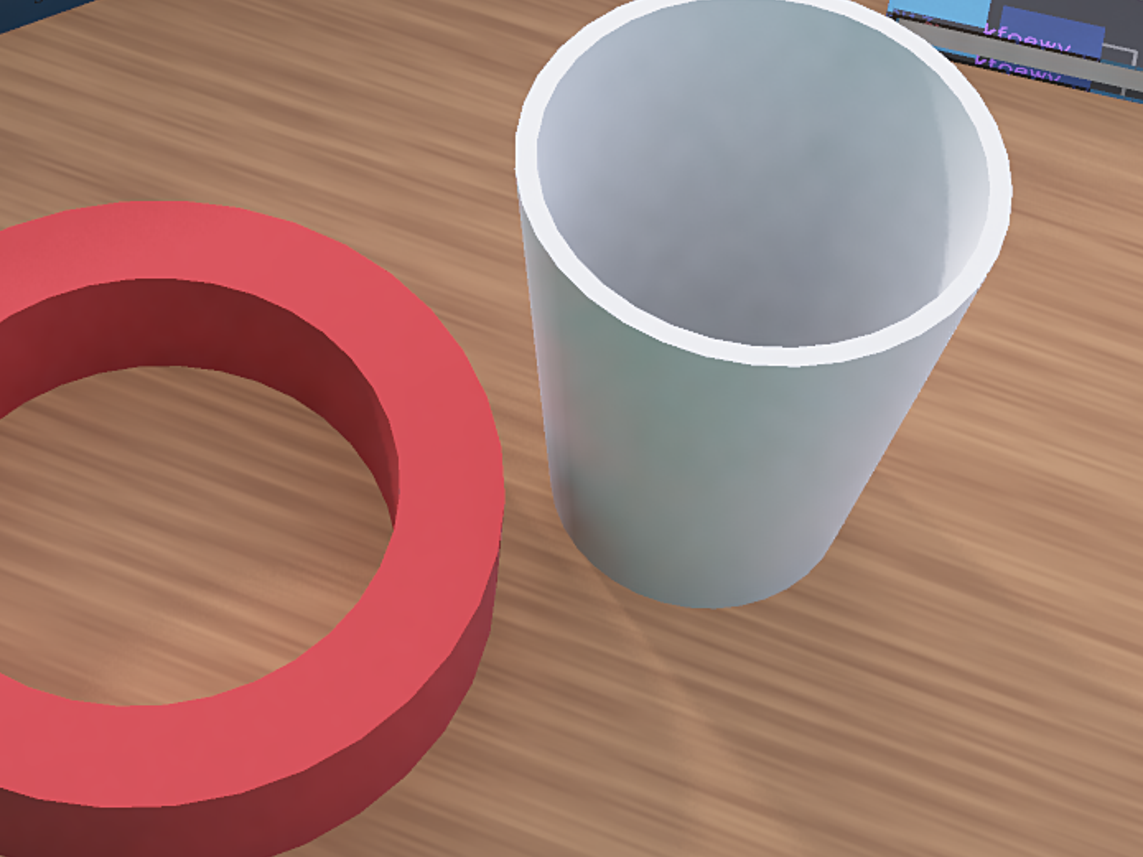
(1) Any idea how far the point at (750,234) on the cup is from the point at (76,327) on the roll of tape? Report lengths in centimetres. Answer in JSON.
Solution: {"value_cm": 10.8}
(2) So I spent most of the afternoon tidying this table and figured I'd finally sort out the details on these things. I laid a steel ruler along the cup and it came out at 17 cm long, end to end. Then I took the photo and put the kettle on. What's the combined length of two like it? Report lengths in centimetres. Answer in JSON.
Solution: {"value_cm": 34}
